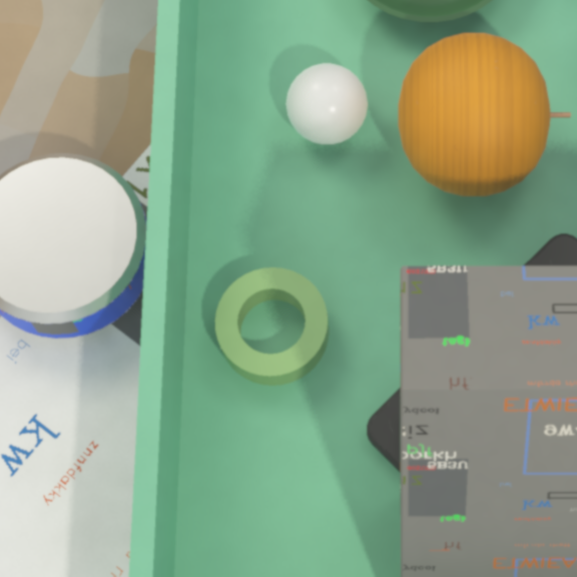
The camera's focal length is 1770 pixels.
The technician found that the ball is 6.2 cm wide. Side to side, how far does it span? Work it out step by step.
Actual size = 6.2 cm (your figure)
No estimate is needed, so the answer is 6.2 cm.
